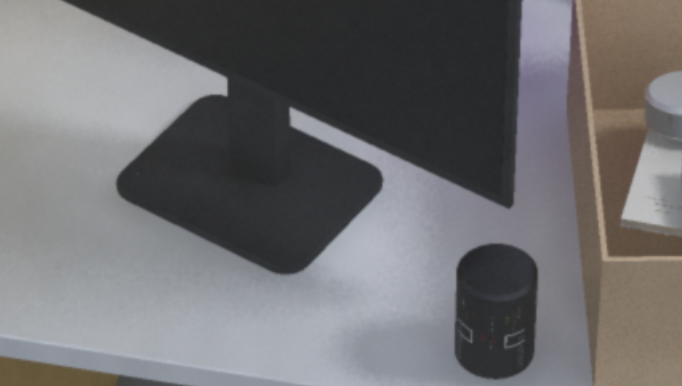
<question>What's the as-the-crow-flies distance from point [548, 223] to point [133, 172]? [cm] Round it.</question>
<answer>40 centimetres</answer>
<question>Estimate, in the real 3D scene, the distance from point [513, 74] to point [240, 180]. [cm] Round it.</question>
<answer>42 centimetres</answer>
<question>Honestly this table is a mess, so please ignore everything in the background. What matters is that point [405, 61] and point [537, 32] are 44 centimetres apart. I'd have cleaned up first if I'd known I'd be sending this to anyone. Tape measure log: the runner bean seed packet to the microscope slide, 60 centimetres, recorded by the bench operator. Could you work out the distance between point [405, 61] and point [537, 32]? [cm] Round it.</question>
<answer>44 centimetres</answer>
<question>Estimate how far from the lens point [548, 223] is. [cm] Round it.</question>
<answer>340 centimetres</answer>
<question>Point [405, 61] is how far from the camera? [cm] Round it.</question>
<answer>319 centimetres</answer>
